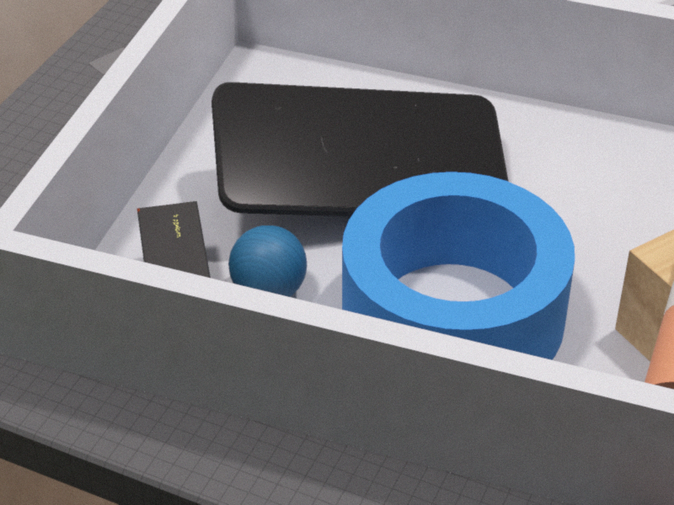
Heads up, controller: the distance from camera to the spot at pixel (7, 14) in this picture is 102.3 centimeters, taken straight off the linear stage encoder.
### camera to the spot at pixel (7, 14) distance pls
102.3 centimeters from the camera.

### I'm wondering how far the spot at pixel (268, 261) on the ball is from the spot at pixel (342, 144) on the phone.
Straight line: 9.6 centimeters.

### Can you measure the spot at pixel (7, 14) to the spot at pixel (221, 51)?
Straight line: 21.8 centimeters.

